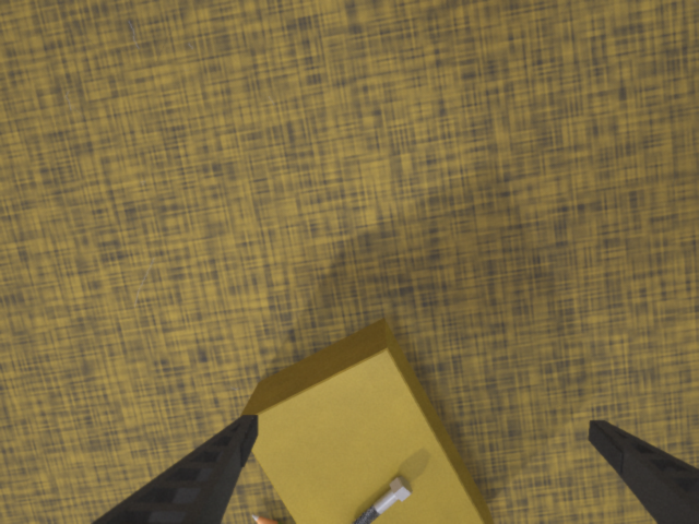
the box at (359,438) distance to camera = 0.24 m.
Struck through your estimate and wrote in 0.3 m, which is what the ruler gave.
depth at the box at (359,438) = 0.3 m.
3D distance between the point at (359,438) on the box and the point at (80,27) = 0.33 m.
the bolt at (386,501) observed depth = 0.3 m.
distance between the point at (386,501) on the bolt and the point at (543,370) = 0.15 m.
